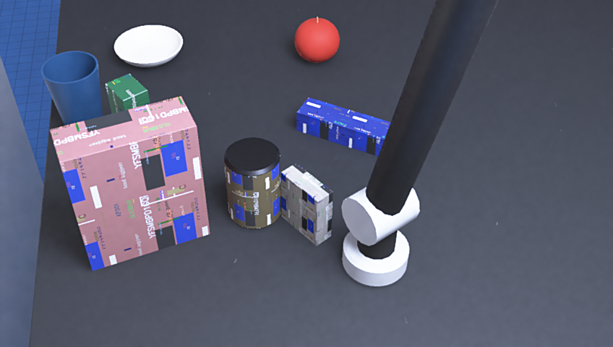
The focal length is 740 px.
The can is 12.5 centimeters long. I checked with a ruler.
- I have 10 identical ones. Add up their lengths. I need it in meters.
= 1.25
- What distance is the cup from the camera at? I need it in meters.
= 1.086
